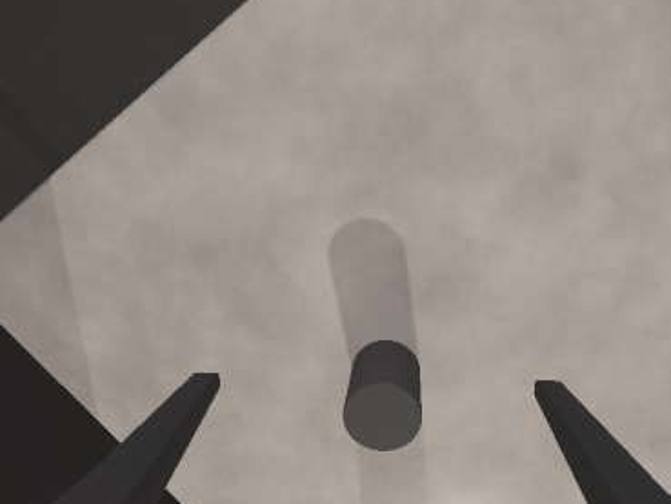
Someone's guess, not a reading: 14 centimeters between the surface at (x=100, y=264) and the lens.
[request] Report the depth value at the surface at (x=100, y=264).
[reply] 36.1 centimeters
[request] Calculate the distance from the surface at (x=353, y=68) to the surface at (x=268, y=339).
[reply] 17.9 centimeters
